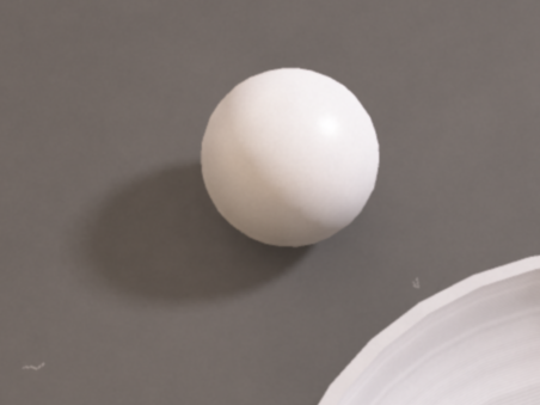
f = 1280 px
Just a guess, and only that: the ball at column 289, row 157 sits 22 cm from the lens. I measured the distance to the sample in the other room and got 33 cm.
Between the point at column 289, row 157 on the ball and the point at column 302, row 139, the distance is 0.5 cm.
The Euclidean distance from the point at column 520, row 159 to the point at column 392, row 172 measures 3.4 cm.
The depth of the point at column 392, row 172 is 33 cm.
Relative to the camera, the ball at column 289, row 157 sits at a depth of 28.4 cm.
